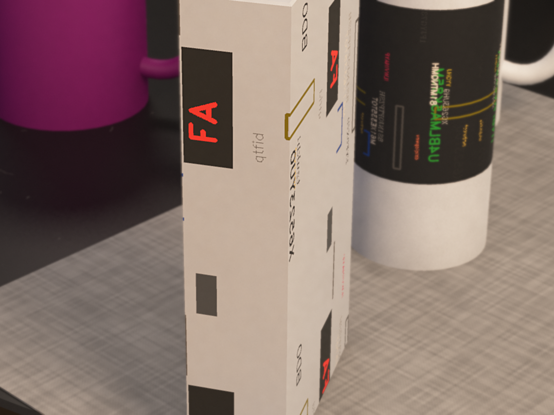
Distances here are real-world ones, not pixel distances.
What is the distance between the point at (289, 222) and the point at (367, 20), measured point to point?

6.3 in

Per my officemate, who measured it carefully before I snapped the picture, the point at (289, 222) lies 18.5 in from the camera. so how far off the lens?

18.5 in

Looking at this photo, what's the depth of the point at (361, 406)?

21.6 in

